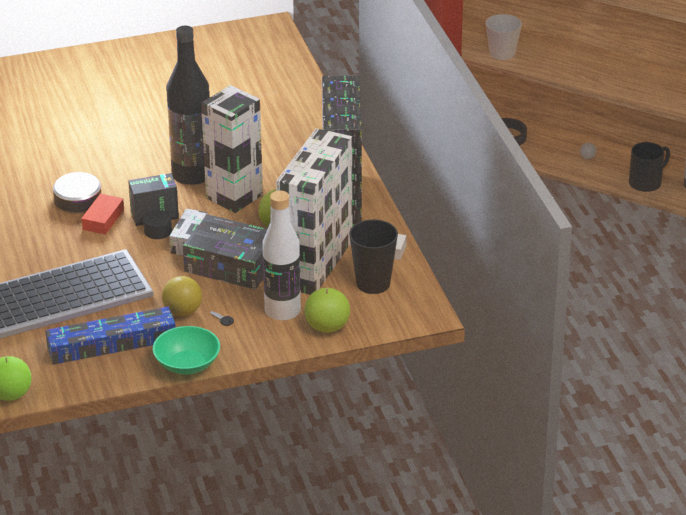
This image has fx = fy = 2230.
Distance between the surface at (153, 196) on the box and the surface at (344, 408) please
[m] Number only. 0.9
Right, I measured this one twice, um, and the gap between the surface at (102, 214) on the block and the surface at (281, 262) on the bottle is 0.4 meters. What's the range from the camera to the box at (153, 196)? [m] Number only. 3.63
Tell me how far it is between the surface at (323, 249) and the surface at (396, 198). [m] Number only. 0.77
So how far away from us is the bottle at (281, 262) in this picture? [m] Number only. 3.39
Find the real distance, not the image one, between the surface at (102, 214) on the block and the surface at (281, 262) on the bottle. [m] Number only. 0.4
